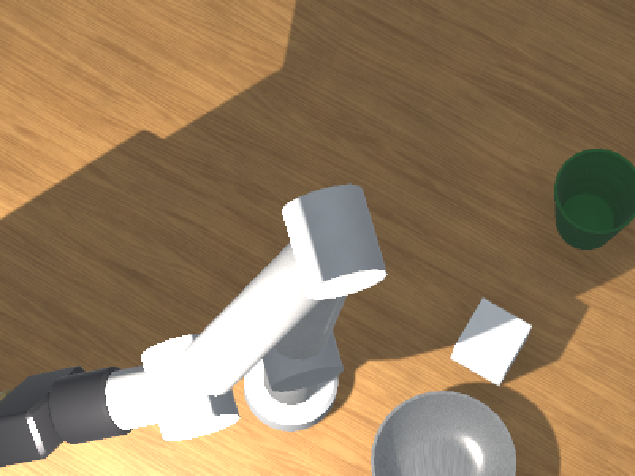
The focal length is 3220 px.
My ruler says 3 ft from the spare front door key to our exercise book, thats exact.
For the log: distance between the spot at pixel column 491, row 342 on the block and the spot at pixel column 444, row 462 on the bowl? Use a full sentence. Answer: From the spot at pixel column 491, row 342 on the block to the spot at pixel column 444, row 462 on the bowl it is 0.4 ft.
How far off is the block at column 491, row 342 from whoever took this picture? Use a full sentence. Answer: The block at column 491, row 342 is at a depth of 10.1 ft.
